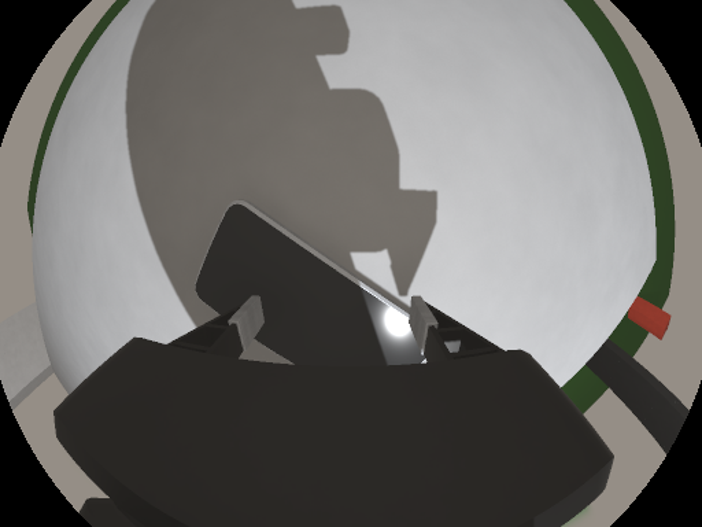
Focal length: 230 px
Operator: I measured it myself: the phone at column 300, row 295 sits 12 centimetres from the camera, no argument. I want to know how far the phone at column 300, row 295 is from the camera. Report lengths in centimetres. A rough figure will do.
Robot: 12 centimetres
